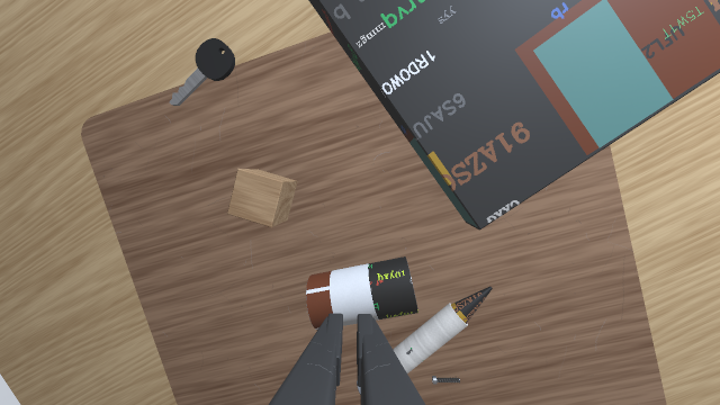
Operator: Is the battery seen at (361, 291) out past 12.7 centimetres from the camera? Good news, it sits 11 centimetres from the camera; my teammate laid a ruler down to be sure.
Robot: no
